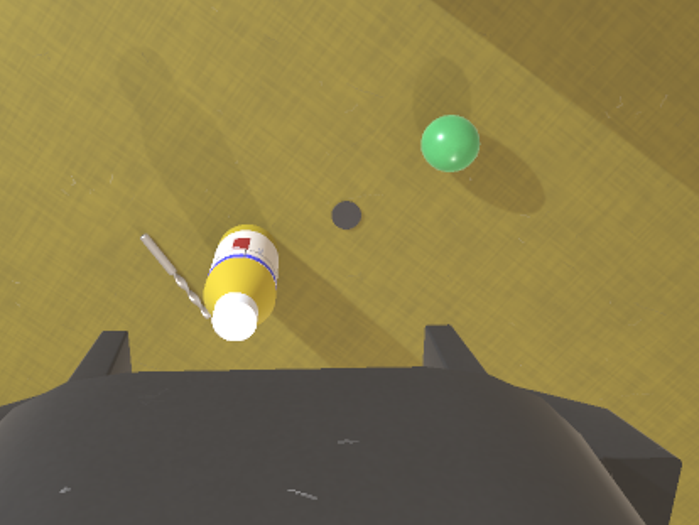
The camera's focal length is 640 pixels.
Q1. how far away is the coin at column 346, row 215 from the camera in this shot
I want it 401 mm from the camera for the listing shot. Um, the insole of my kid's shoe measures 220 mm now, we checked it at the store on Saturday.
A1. The depth of the coin at column 346, row 215 is 524 mm.

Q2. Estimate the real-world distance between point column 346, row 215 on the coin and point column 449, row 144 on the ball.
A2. A string stretched from point column 346, row 215 on the coin to point column 449, row 144 on the ball would measure 105 mm.

